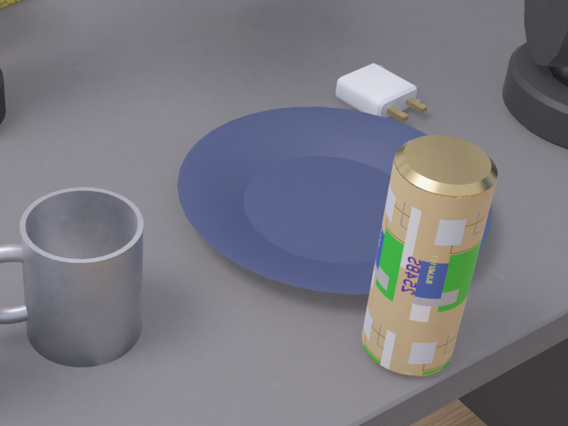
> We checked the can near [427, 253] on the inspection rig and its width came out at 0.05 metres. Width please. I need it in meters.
0.05
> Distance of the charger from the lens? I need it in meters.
0.8
